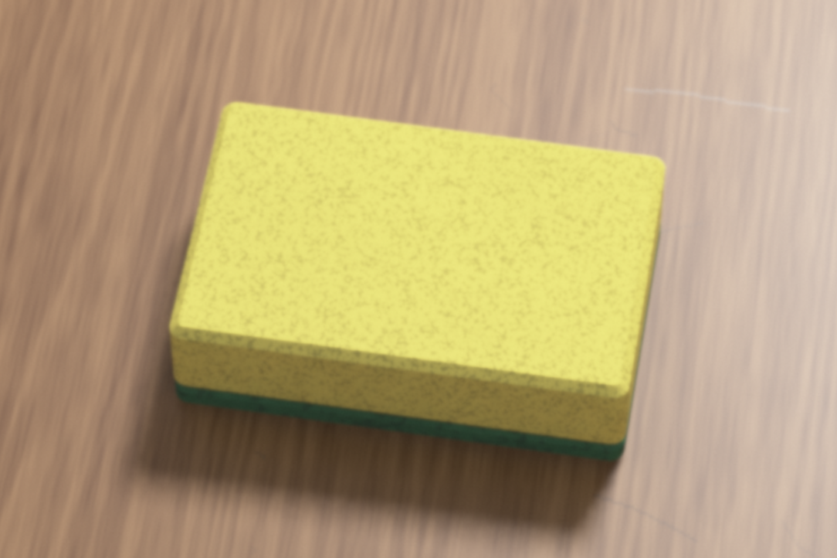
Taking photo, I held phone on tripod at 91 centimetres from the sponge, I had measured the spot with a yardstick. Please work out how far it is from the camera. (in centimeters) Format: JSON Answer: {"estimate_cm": 91}
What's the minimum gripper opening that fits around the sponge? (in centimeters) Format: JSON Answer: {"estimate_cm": 7}
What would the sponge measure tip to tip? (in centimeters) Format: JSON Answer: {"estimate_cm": 10.3}
